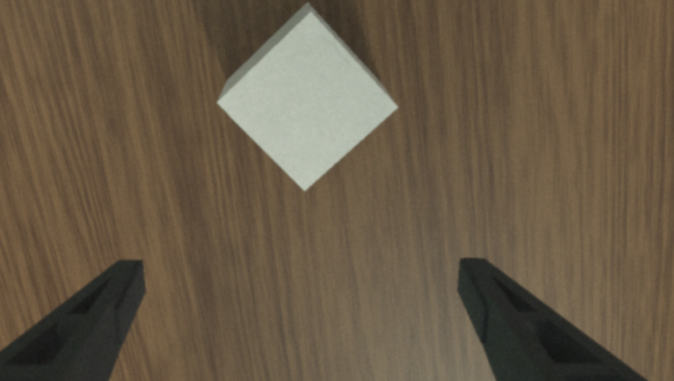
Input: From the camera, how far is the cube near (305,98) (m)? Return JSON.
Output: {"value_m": 0.178}
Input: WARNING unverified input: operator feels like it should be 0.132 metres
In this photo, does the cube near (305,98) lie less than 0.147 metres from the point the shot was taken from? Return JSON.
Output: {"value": false}
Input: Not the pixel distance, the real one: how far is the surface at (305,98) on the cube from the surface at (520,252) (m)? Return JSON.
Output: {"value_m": 0.095}
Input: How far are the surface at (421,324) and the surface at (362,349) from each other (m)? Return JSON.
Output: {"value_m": 0.021}
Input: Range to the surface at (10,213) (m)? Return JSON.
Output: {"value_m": 0.215}
